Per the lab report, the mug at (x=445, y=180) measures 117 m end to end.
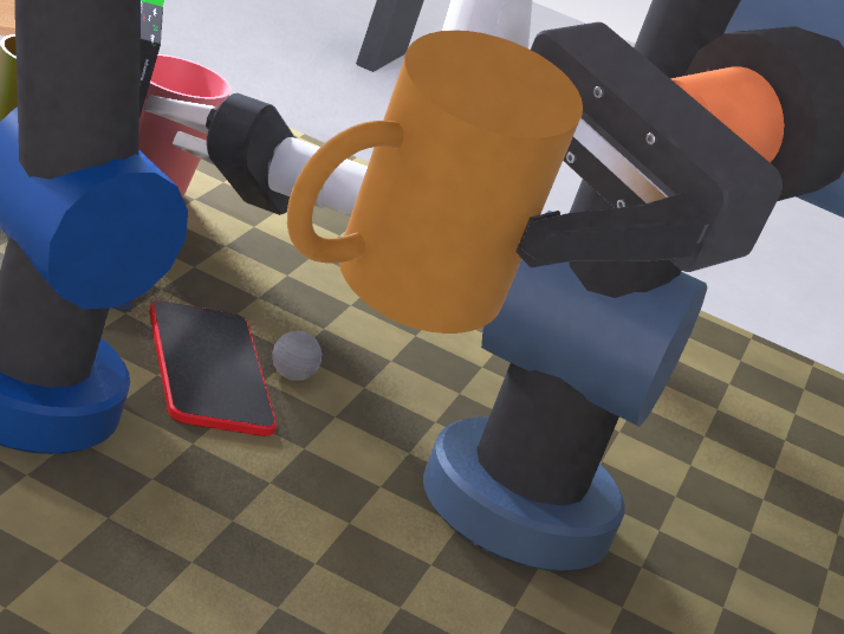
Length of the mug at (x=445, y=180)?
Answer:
About 117 mm, going by the photo. Is 117 m a typo?
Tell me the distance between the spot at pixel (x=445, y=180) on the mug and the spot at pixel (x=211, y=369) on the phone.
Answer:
623 mm
